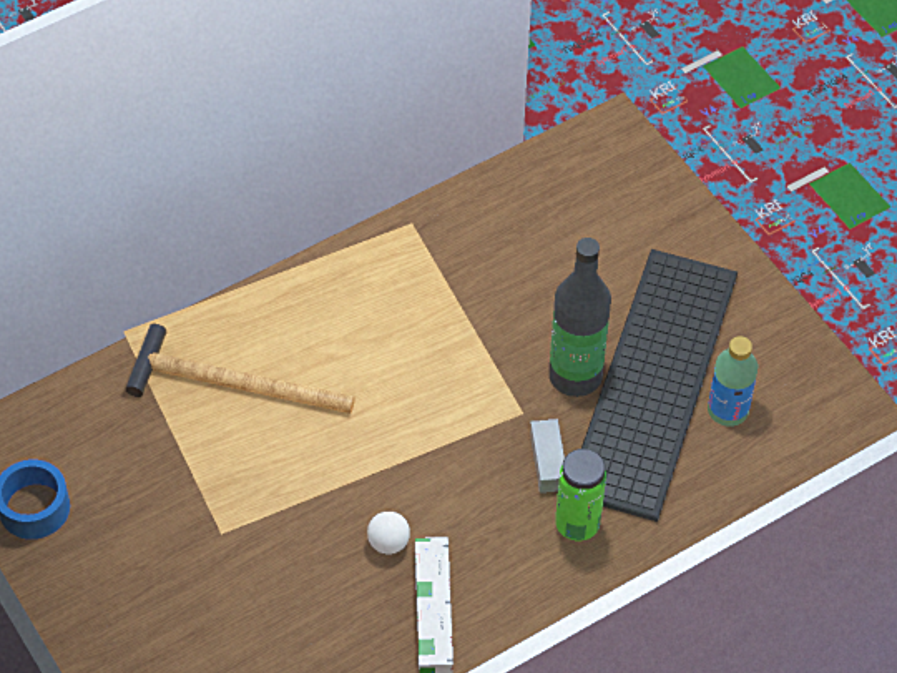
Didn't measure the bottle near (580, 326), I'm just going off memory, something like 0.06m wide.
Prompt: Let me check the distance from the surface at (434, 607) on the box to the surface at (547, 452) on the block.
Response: about 0.28m

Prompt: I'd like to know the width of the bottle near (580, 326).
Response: about 0.07m

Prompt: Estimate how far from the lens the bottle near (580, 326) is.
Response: about 3.2m

